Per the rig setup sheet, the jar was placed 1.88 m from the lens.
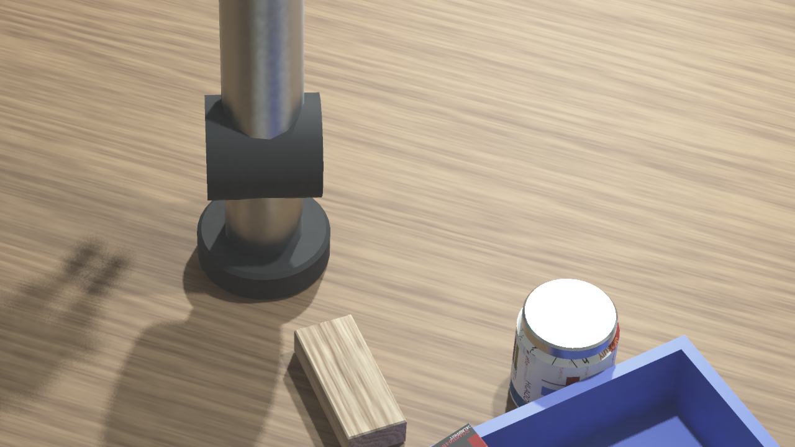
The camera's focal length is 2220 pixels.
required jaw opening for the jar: 0.1 m
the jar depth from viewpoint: 1.88 m
